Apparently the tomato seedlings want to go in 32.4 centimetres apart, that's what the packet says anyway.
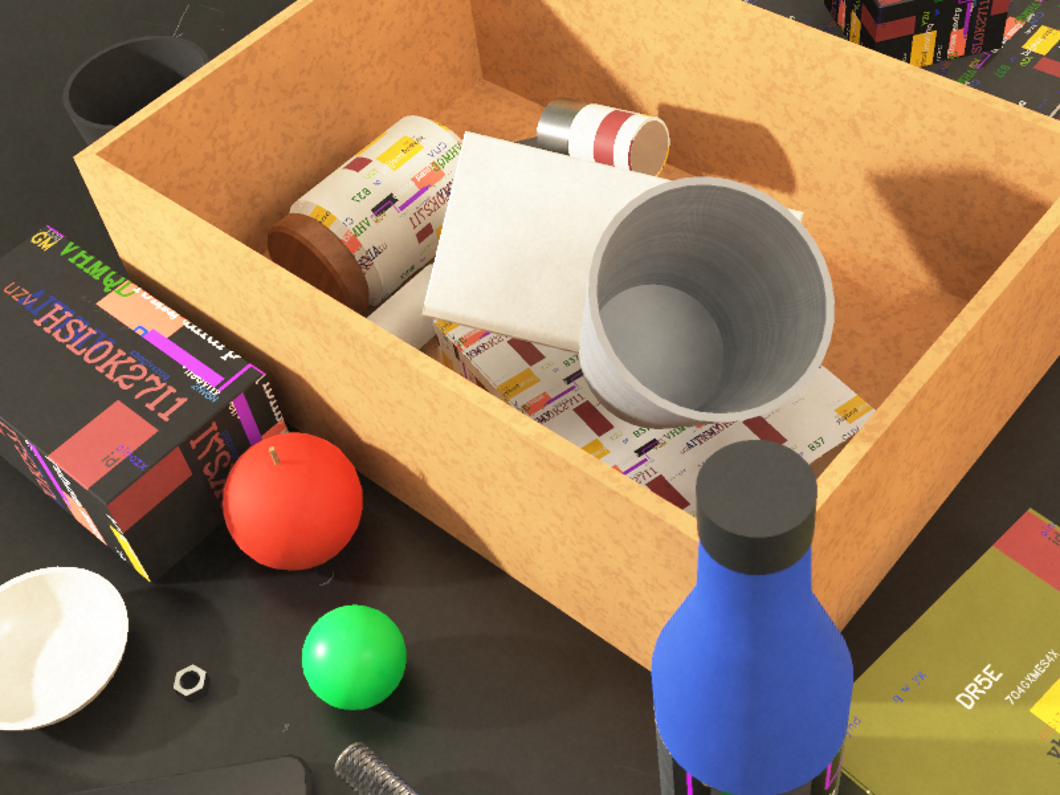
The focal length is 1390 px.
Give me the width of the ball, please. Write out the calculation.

Distance: about 55.8 cm
Opposite edges: (302, 657), (406, 657)
Apparent size = 406 - 302 = 104 px
Real size = distance * apparent size / focal length = 55.8 * 104 / 1390 = 4.2 cm
